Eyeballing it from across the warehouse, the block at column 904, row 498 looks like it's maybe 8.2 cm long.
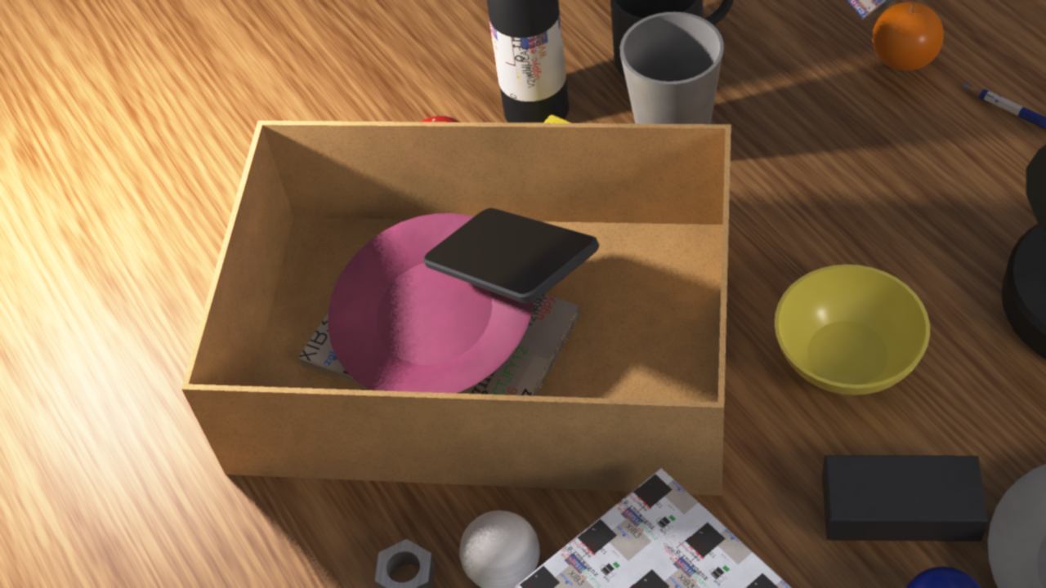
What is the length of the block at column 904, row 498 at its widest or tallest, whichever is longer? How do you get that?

Depth ≈ 102.5 cm
Endpoints: (824, 498), (984, 498)
Apparent size = 984 - 824 = 160 px
Focal length ≈ 1460 px
Real size = depth * apparent size / focal length = 102.5 * 160 / 1460 = 11.2 cm
